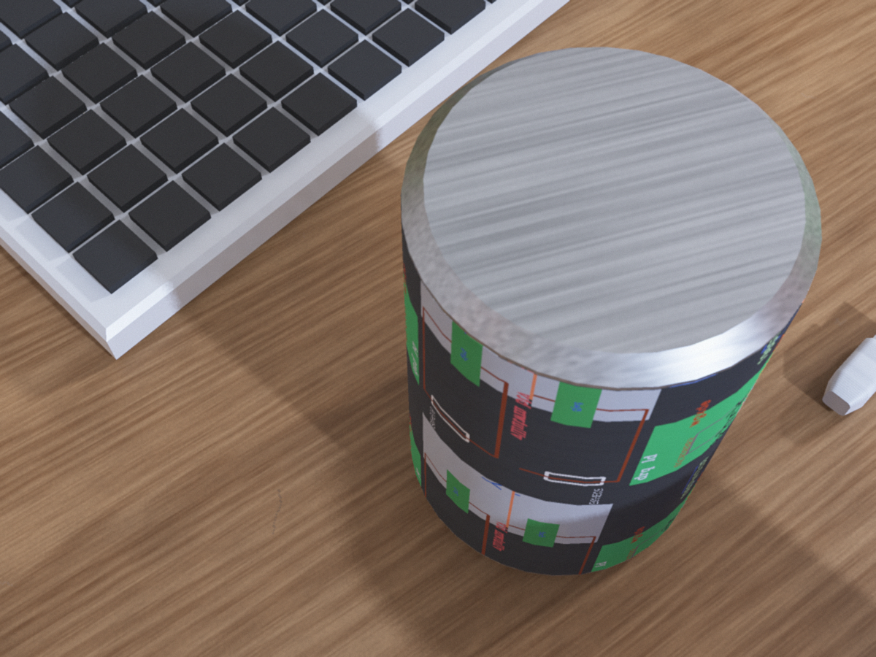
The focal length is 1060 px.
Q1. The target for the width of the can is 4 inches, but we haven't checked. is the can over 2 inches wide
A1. Yes

